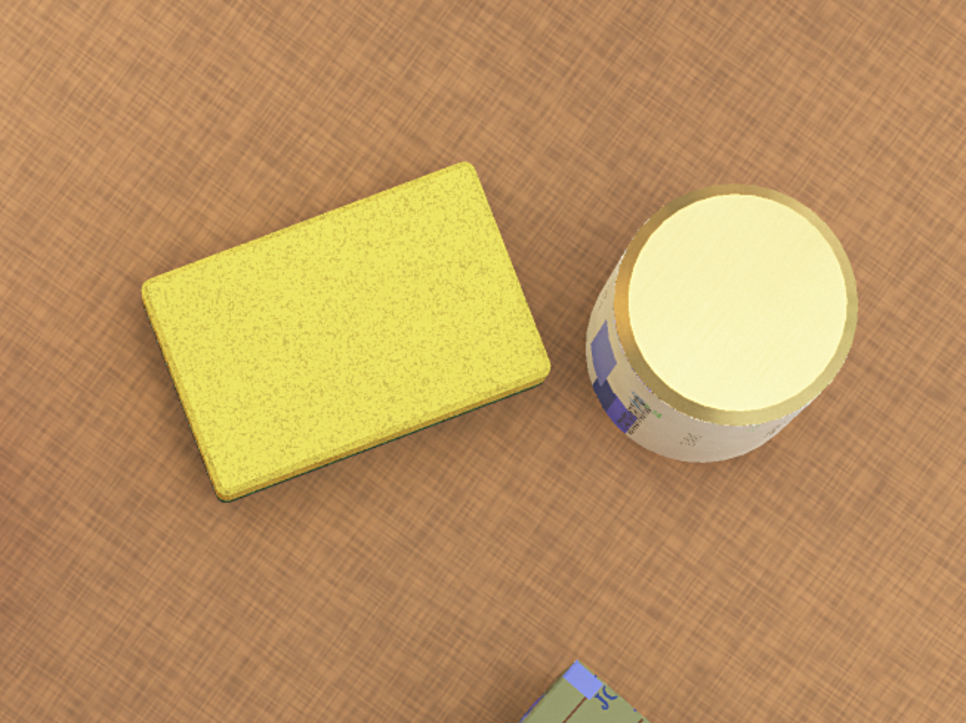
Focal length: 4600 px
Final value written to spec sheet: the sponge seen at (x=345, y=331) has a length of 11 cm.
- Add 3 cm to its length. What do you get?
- 14 cm
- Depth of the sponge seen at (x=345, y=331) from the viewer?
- about 142 cm
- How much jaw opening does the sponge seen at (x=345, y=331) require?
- about 7 cm
